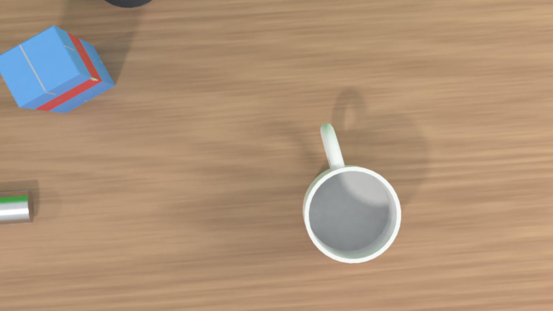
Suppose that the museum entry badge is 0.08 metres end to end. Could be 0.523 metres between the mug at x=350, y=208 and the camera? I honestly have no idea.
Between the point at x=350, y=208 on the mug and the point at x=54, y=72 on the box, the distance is 0.307 metres.
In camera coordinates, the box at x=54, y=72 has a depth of 0.921 metres.
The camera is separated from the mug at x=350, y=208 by 1.12 metres.
